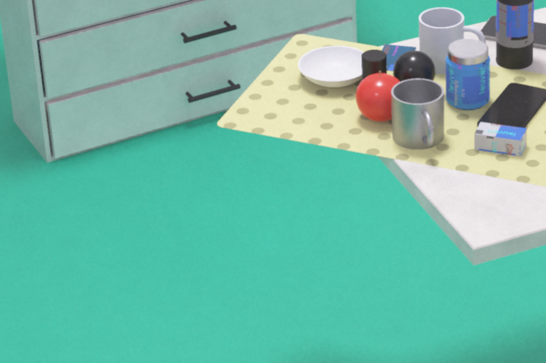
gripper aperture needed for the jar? Maybe 0.07 metres.
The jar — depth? Its depth is about 2.95 metres.
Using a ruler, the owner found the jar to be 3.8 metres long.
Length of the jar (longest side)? It looks closer to 0.11 metres, so I'd double-check that 3.8 metres.
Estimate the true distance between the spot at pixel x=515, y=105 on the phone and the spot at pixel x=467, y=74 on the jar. I get 0.09 metres.
